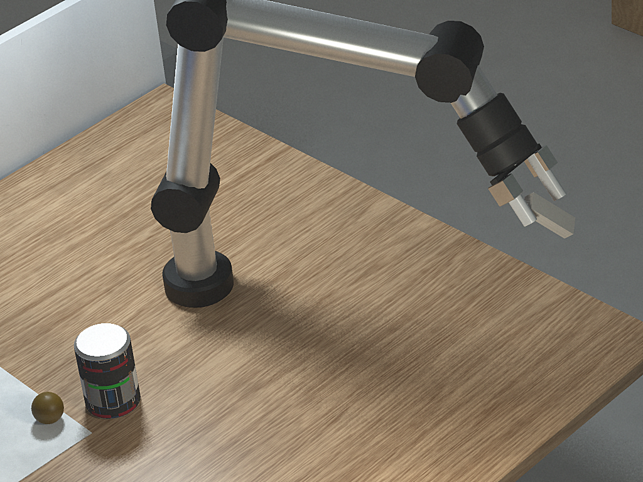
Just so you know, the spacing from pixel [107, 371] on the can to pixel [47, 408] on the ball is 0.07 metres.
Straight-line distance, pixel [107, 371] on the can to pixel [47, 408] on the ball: 0.07 metres.
